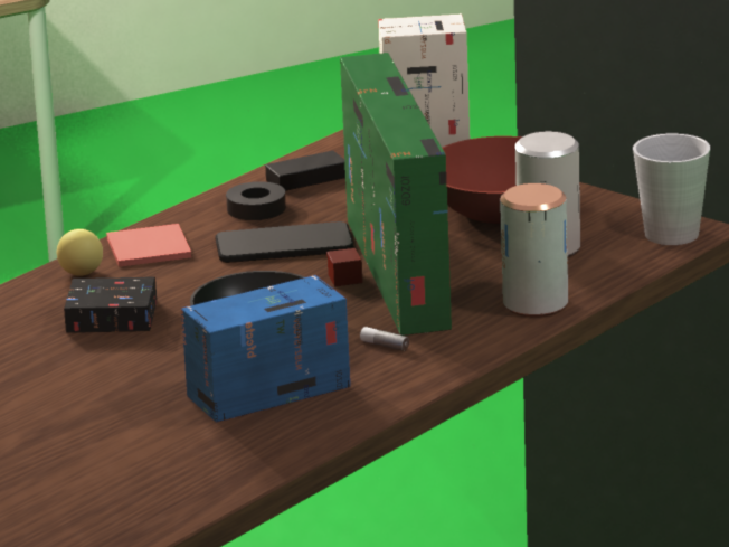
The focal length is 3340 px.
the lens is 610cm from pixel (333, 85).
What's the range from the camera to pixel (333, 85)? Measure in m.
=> 6.1
